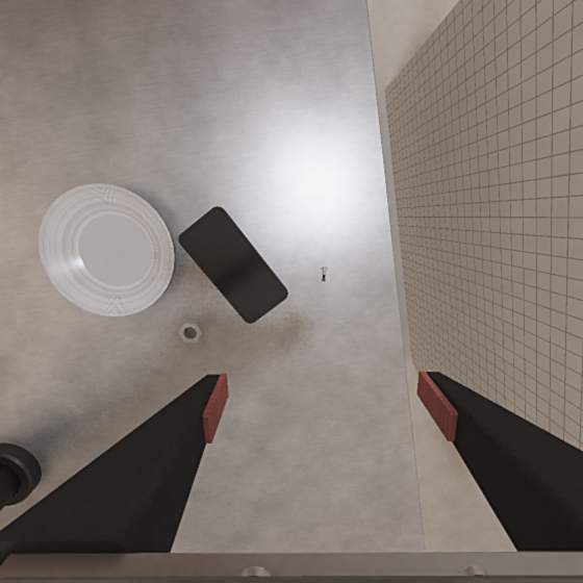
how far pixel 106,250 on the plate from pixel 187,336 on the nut 14.4 cm
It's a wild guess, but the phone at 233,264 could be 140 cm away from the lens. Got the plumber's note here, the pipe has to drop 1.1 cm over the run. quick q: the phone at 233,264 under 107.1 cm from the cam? Yes
